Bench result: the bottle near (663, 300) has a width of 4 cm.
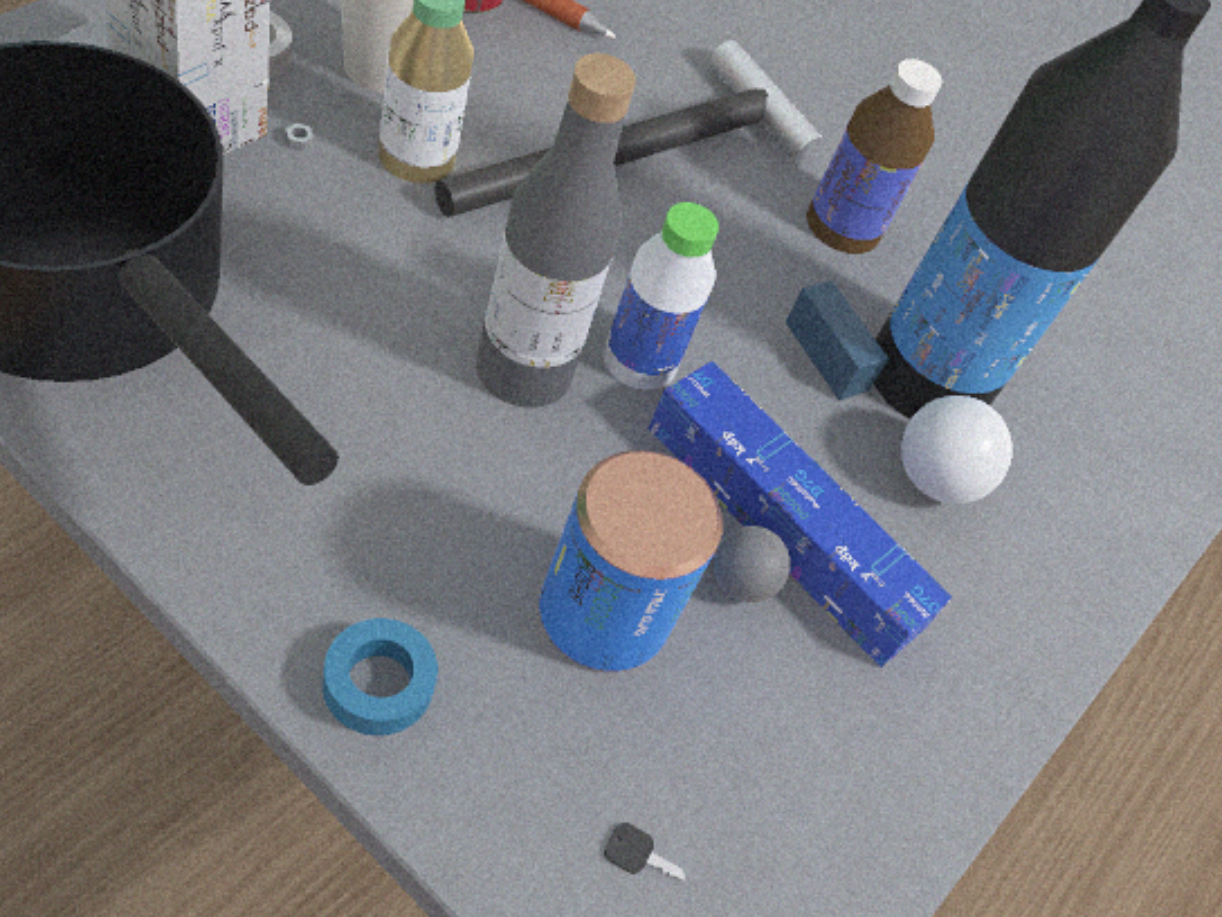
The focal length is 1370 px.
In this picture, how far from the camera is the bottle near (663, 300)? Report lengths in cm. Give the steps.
Real span ≈ 4.0 cm (as stated)
Edge pixels: (628, 283), (702, 309)
Span in the image = √((702 − 628)² + (309 − 283)²) = 78 px
Distance = focal length × real span / span in the image = 1370 × 4.0 / 78 = 70.3 cm
